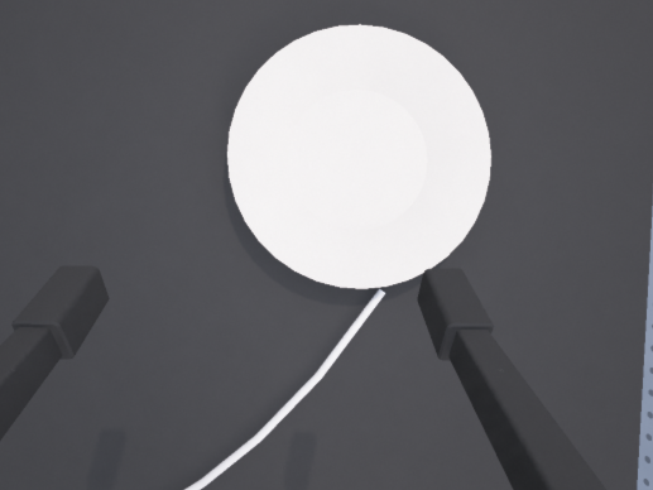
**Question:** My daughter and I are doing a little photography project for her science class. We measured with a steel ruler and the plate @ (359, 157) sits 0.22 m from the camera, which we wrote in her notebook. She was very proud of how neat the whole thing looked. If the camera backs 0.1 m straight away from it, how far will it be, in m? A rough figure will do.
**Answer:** 0.32 m

